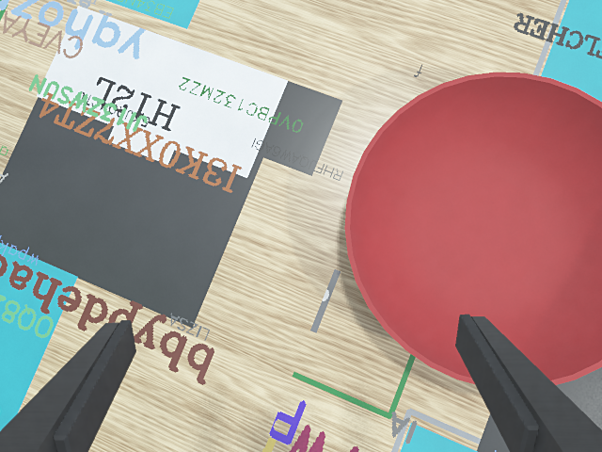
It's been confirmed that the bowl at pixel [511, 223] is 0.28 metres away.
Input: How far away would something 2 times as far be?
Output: 0.56 metres
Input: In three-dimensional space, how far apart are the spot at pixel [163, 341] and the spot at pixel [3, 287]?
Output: 0.112 metres
